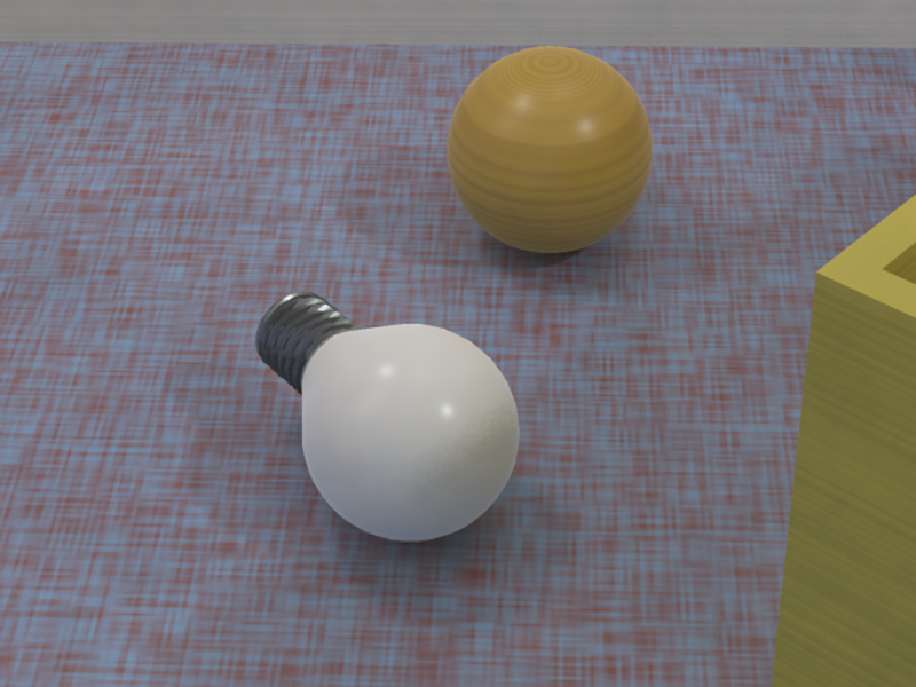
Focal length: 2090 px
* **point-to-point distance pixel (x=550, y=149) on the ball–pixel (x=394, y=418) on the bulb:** 13.5 centimetres
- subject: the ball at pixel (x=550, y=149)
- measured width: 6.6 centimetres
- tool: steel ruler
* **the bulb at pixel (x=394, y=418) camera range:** 55.2 centimetres
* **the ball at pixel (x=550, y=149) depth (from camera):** 65.4 centimetres
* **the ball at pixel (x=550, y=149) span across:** 6.6 centimetres
